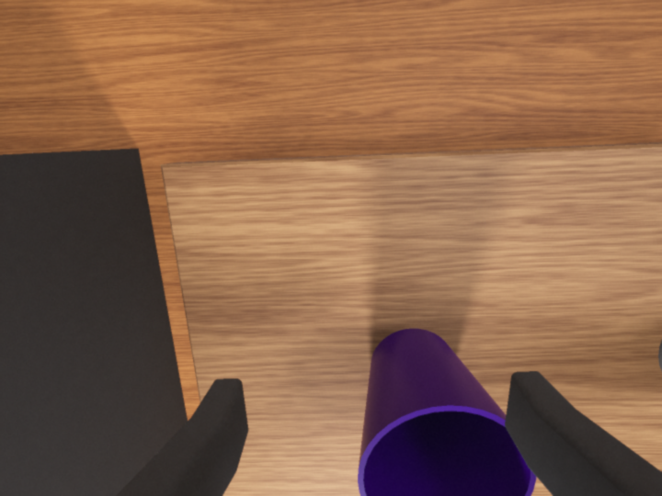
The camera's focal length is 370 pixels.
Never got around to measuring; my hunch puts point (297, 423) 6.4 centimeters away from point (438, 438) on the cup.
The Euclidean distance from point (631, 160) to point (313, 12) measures 70.3 centimeters.
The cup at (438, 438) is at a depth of 25.4 centimeters.
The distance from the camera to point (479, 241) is 25.5 centimeters.
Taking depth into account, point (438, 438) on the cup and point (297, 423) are 11.2 centimeters apart.
